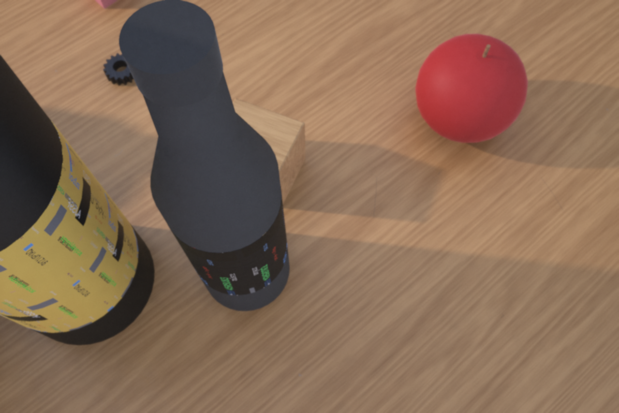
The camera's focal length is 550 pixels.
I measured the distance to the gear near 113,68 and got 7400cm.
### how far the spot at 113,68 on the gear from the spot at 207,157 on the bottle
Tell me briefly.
roughly 27.9cm

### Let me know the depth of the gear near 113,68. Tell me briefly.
7400cm can't be right. It looks like about 44.6cm.

